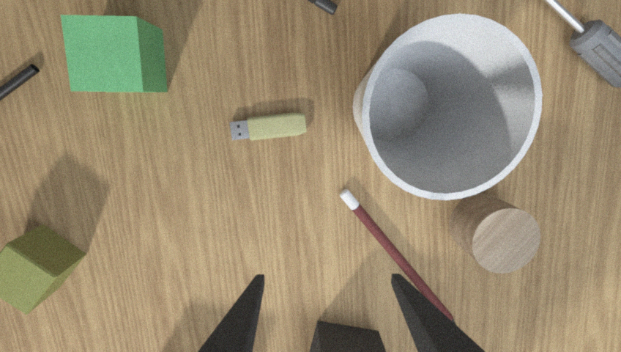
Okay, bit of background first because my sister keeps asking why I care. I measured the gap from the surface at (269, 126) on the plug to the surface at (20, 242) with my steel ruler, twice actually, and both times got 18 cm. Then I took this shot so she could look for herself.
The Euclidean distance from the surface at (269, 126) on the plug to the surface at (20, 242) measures 18 cm.
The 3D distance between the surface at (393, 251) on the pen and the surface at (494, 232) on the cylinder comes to 7.1 cm.
